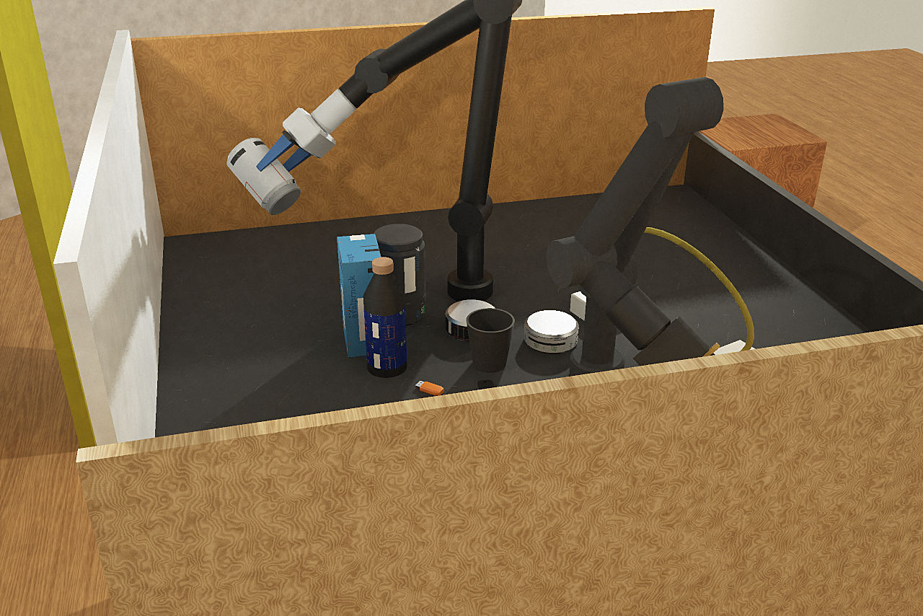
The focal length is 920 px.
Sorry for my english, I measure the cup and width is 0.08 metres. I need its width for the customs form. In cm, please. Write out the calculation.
Physical size ~ 8.0 cm (as stated)
There's nothing to calculate: the width is 8.0 cm.
